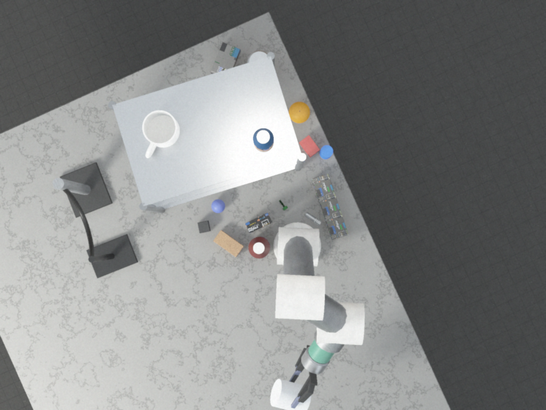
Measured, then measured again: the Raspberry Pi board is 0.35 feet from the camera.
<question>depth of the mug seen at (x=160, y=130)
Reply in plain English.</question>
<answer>Close to 8.4 feet.</answer>
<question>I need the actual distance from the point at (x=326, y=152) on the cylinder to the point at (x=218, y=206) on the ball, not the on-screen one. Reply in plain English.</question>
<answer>About 1.1 feet, straight-line.</answer>
